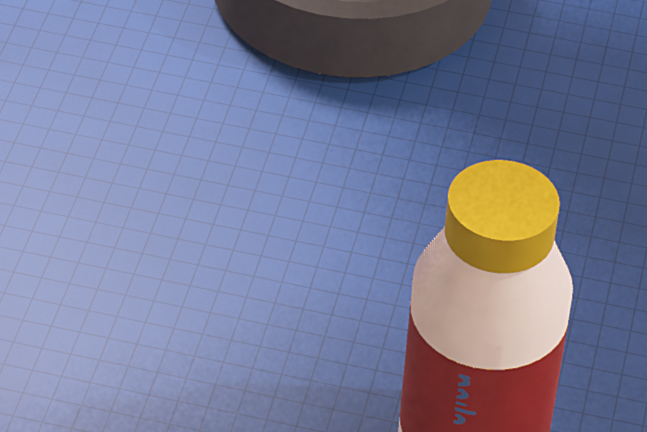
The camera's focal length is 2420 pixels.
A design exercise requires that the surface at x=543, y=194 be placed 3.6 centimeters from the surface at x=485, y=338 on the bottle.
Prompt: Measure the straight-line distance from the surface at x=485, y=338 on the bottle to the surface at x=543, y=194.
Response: 4.2 centimeters

